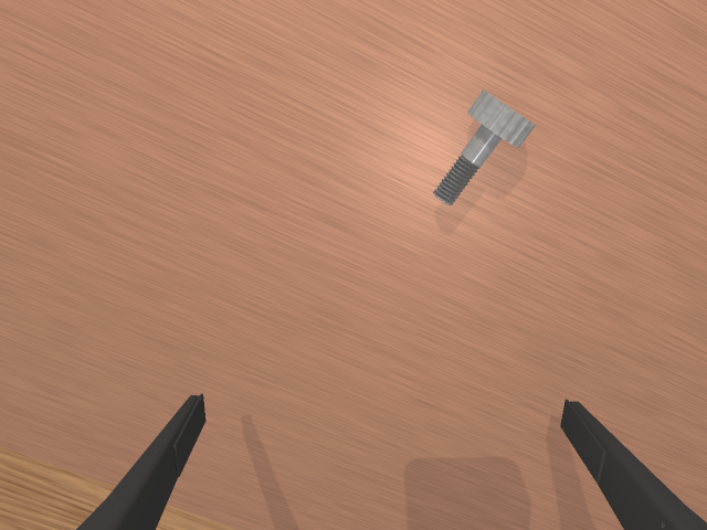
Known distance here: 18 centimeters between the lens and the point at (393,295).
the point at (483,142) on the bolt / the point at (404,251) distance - 5 centimeters.
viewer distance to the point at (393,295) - 18 centimeters.
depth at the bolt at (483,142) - 14 centimeters.
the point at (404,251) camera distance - 17 centimeters.
